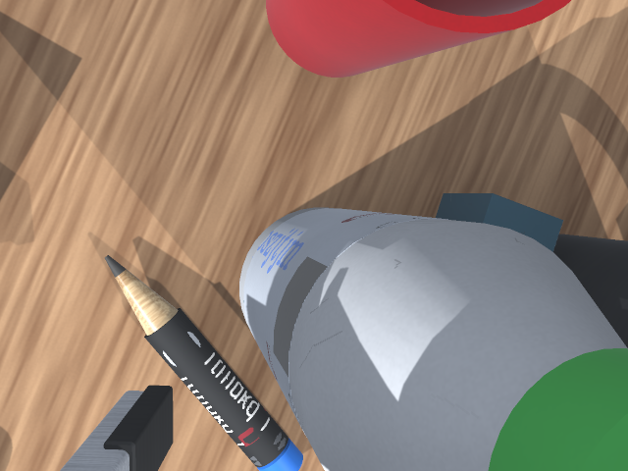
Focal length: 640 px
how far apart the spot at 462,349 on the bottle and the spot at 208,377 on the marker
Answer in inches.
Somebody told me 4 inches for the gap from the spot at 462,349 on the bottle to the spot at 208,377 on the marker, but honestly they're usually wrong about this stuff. 5.2 inches.
